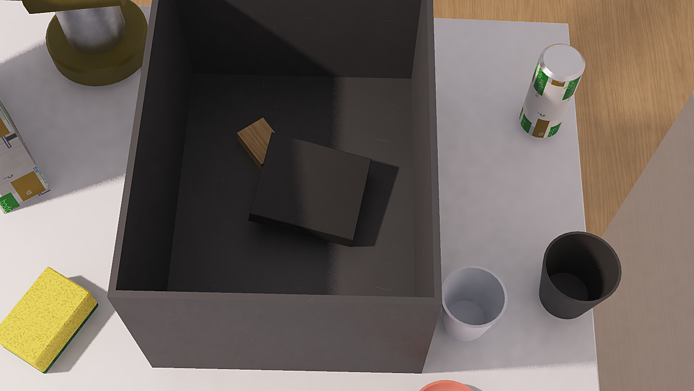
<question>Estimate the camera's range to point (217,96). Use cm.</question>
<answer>115.7 cm.</answer>
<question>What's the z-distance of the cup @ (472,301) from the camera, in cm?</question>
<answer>102.9 cm.</answer>
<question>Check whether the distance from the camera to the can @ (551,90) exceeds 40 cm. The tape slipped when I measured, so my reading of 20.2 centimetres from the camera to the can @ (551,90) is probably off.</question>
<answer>Yes.</answer>
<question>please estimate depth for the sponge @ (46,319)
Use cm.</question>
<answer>97.8 cm.</answer>
